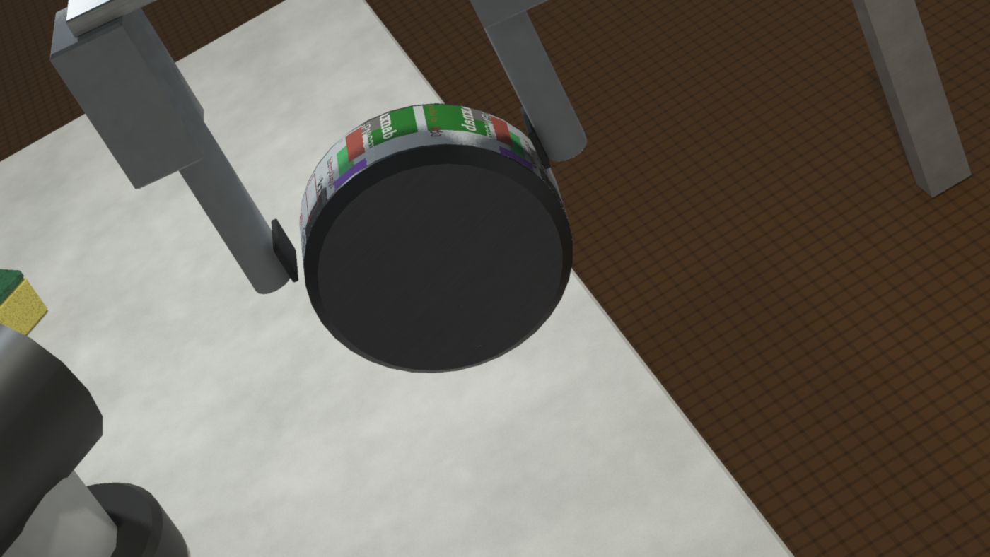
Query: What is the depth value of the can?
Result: ~59 cm
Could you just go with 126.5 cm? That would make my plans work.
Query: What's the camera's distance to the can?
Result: ~59 cm
